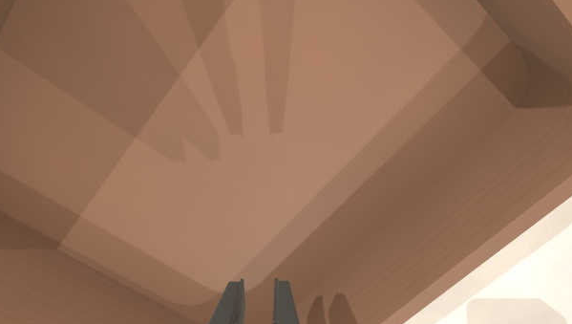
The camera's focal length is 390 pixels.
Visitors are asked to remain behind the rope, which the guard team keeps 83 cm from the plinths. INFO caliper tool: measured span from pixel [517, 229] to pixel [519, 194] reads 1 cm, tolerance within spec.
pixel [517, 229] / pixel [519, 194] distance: 1 cm
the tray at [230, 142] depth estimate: 13 cm
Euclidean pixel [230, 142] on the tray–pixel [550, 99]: 10 cm
